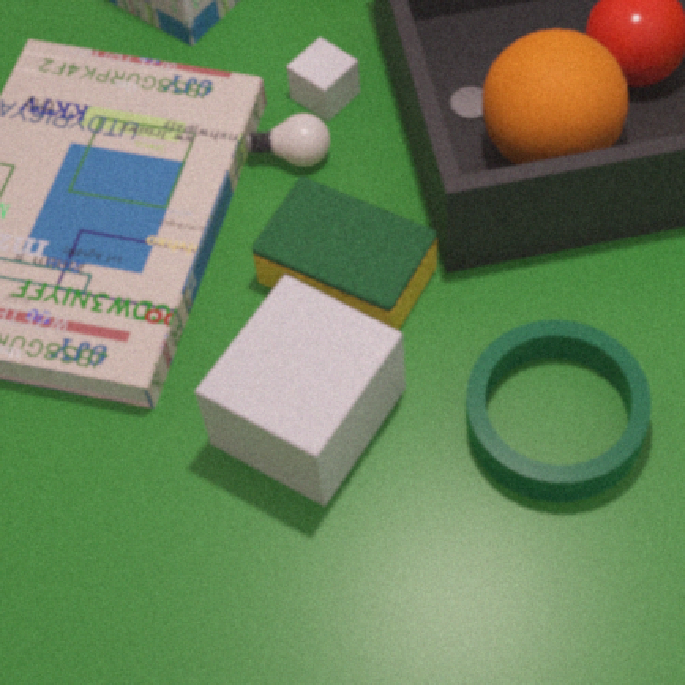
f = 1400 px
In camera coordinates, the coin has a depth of 85.2 centimeters.
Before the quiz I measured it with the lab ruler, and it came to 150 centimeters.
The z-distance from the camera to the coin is 150 centimeters.
